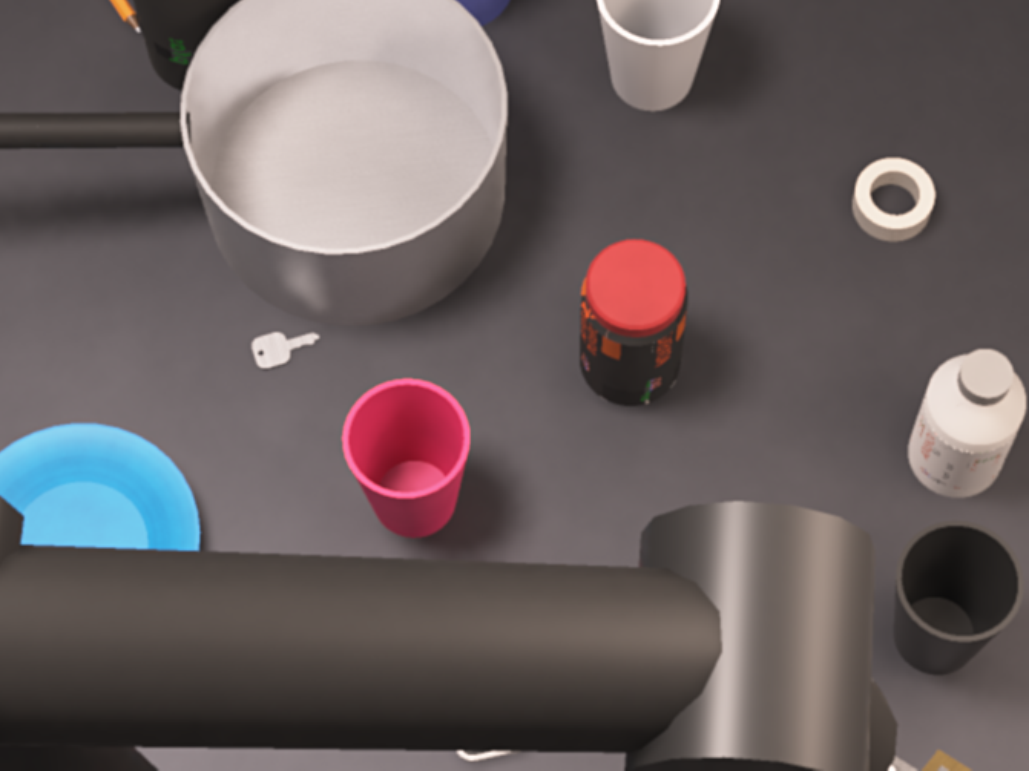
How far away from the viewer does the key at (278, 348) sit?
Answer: 5.5 ft.
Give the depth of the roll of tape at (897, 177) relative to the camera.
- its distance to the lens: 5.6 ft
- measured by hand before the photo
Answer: 5.6 ft.
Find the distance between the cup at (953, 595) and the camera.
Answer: 5.2 ft.
